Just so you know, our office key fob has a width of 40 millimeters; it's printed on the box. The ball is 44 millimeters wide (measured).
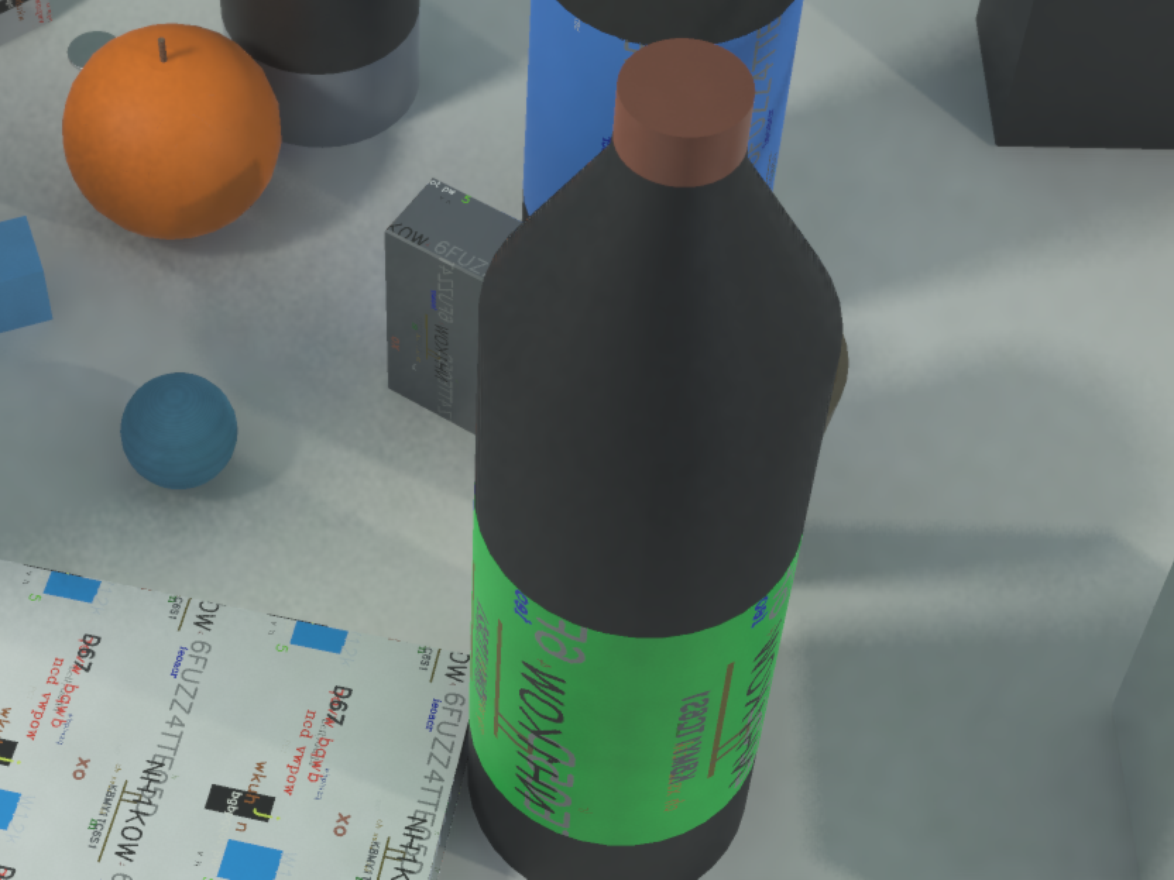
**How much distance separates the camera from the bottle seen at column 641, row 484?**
655 millimeters

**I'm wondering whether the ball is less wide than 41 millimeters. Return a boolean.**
false

